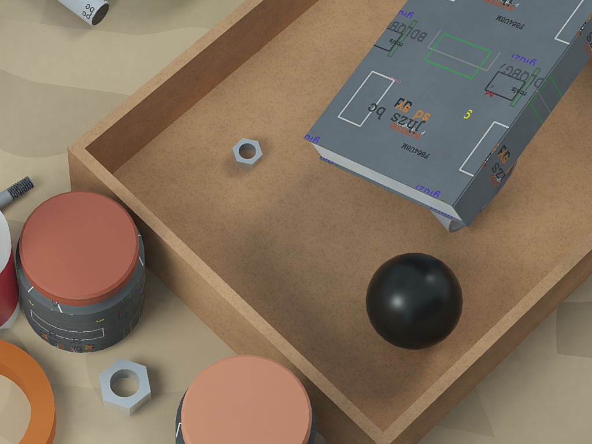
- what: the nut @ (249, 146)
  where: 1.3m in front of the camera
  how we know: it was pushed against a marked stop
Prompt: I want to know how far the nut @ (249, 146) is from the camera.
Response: The nut @ (249, 146) sits 1.3m from the camera.

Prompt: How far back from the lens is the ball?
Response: The camera is separated from the ball by 1.21m.

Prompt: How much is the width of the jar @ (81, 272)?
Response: The physical width of the jar @ (81, 272) comes out to 0.07m.

